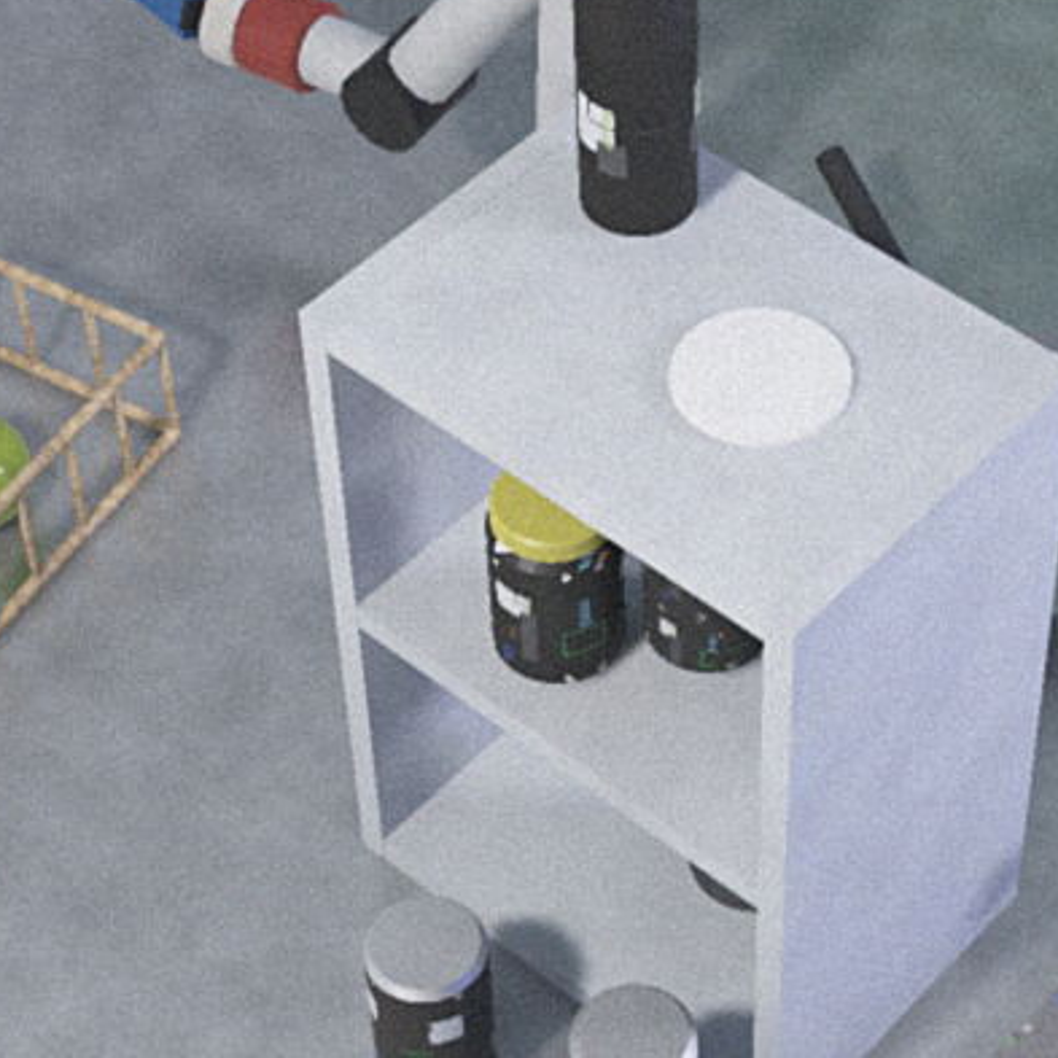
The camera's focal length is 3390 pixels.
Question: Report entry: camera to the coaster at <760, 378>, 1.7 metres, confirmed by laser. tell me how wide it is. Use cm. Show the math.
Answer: Distance ≈ 170.0 cm (given)
Endpoints: (671, 376), (849, 376)
Apparent span = 849 − 671 = 178 px
True span = distance × apparent span / focal length = 170.0 × 178 / 3390 = 8.9 cm
